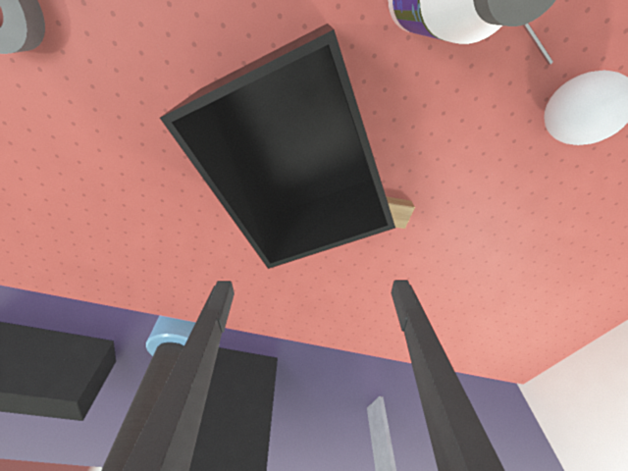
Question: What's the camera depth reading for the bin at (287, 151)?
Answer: Approx. 29.2cm.

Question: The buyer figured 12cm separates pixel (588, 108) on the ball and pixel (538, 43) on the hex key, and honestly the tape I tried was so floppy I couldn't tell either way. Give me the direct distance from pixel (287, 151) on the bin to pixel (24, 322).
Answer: Approx. 219.6cm.

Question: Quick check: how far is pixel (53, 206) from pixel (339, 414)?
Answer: Approx. 265.9cm.

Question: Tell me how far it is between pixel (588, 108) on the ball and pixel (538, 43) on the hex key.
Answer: Approx. 6.6cm.

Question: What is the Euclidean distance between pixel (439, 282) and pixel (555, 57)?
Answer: Approx. 27.3cm.

